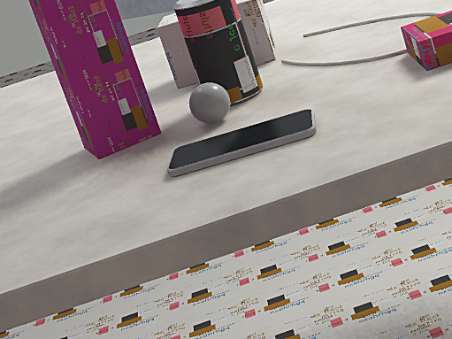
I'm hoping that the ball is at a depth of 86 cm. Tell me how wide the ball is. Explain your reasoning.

Depth ≈ 105.5 cm
Edges: (189, 103), (229, 103)
Apparent span = 229 - 189 = 40 px
Focal length ≈ 1020 px
Actual span = depth × apparent span / focal length = 105.5 × 40 / 1020 = 4.1 cm
